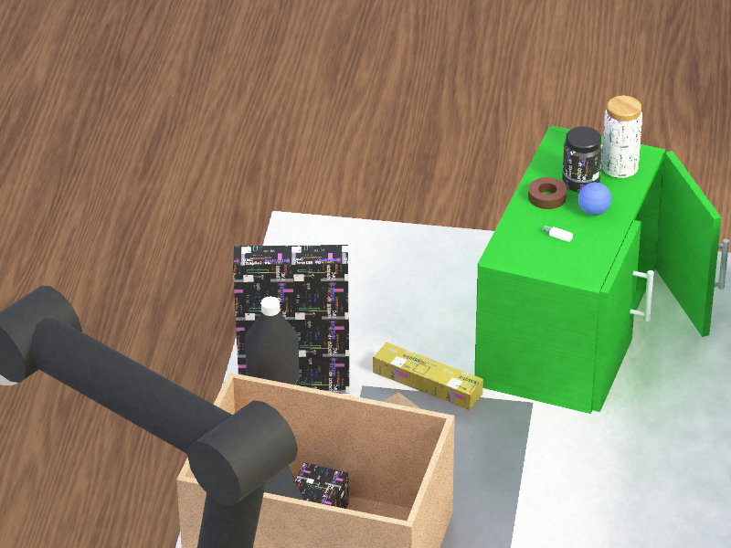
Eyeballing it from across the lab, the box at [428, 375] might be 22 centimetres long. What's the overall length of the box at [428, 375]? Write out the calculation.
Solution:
Distance ≈ 463.5 cm
Edges: (375, 355), (480, 396)
Size in the image = √((480 − 375)² + (396 − 355)²) = 113 px
Focal length ≈ 2670 px
Actual size = distance × size in the image ÷ focal length = 463.5 × 113 ÷ 2670 = 19.6 cm
